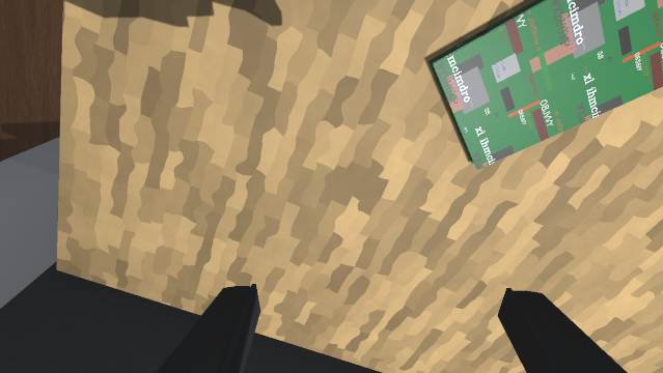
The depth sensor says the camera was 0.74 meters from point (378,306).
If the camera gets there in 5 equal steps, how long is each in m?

0.148 meters

